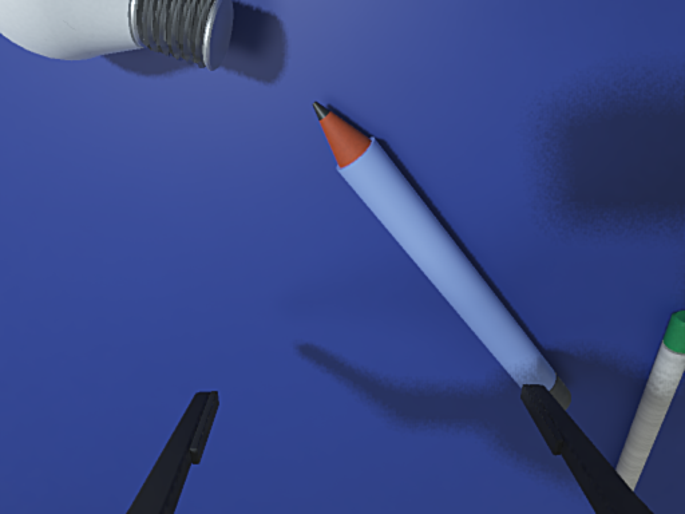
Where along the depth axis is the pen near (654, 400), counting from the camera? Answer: 166 mm
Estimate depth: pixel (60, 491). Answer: 272 mm
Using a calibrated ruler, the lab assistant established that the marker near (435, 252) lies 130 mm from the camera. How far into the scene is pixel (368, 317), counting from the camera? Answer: 164 mm
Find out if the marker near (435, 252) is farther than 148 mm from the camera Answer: No
